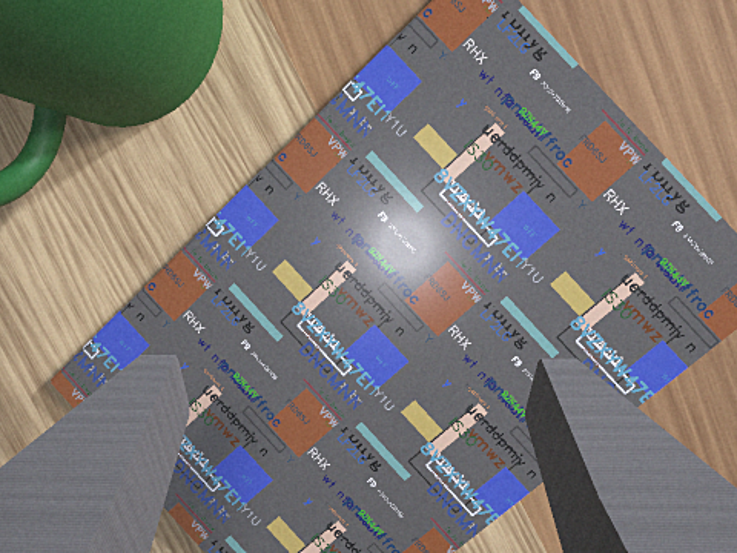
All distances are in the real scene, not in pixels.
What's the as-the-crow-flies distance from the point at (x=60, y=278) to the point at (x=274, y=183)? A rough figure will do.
10 cm.
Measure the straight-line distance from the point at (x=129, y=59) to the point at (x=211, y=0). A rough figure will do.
5 cm.
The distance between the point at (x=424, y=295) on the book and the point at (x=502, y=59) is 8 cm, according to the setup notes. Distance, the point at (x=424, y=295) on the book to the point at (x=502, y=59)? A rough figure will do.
8 cm.
